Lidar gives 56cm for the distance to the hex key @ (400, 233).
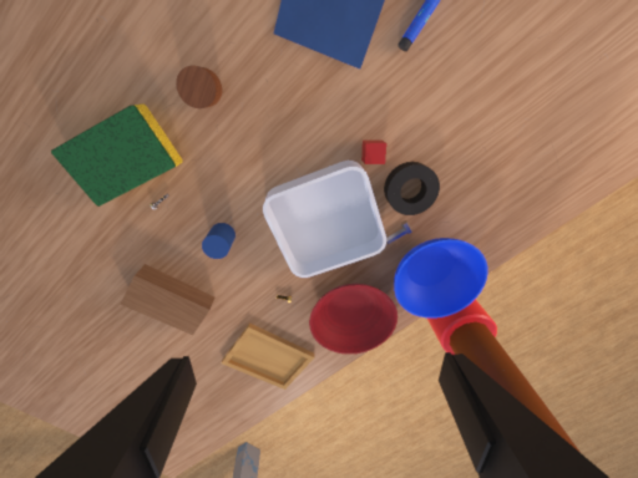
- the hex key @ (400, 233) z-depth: 56cm
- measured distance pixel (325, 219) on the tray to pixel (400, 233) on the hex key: 14cm
